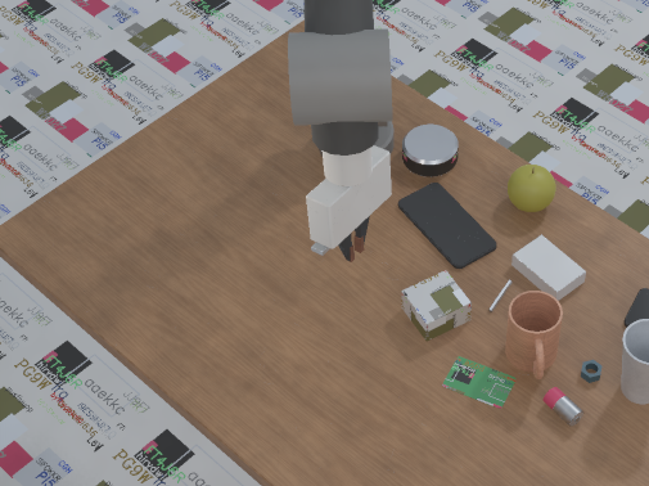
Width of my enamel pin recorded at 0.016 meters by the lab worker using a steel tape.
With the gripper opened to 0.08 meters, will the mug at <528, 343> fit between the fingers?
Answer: Yes
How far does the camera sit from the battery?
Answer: About 1.62 meters
